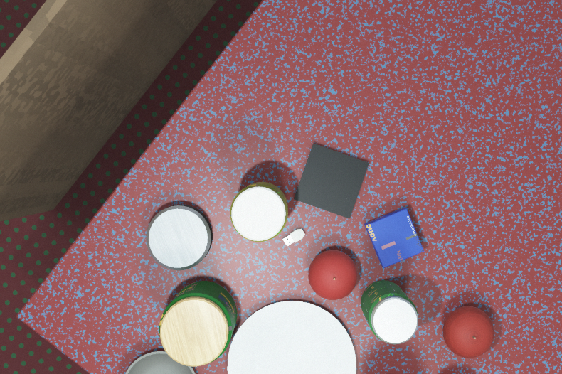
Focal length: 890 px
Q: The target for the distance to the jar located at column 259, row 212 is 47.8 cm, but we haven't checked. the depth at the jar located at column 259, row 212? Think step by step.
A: Actual size ≈ 6.8 cm
Opposite edges: (230, 211), (287, 211)
Apparent size = 287 - 230 = 57 px
Distance = focal length · actual size / apparent size = 890 · 6.8 / 57 = 106.2 cm
